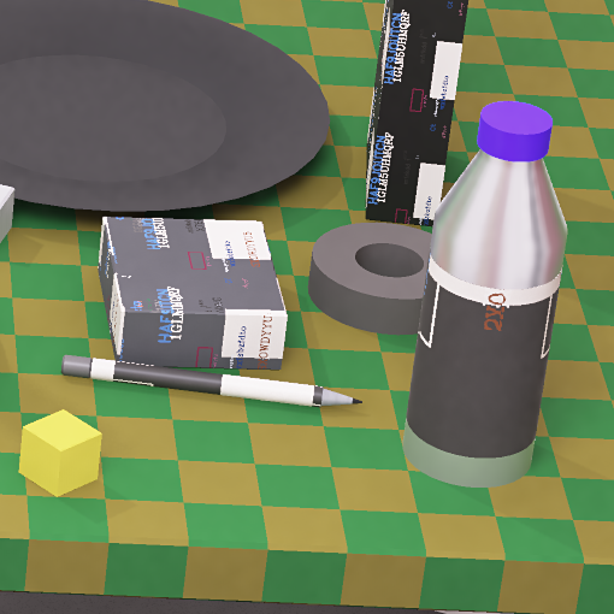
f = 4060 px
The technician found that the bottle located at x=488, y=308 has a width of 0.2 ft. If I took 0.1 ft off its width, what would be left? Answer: 0.1 ft.
